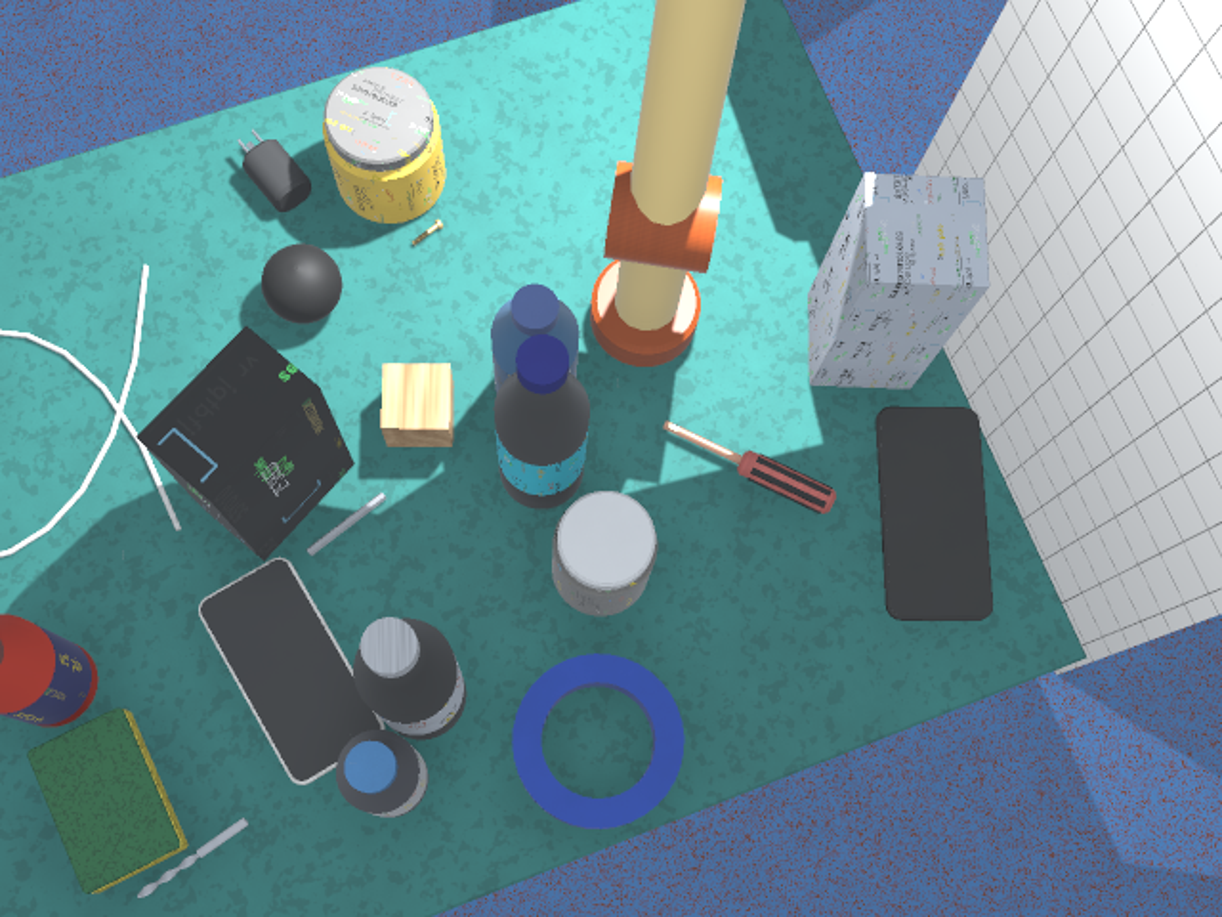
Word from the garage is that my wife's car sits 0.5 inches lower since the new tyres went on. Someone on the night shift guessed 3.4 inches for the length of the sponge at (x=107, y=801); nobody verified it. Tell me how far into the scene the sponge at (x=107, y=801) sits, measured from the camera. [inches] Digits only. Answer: 36.7
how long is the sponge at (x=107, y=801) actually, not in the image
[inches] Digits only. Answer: 4
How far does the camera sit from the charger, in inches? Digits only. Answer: 41.3
